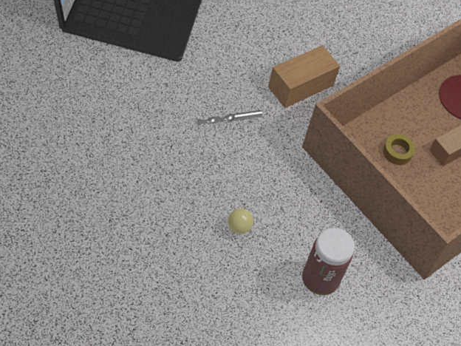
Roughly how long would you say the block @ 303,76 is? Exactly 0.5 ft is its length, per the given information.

0.5 ft.

